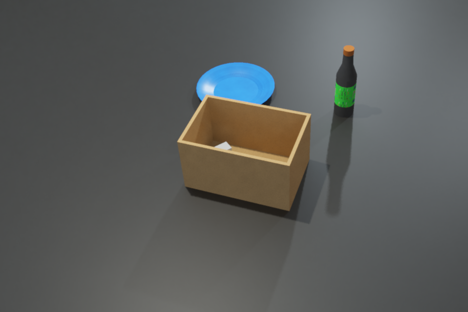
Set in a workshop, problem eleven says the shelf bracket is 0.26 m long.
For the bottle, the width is 0.06 m.
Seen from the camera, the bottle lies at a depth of 1.75 m.
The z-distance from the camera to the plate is 1.99 m.
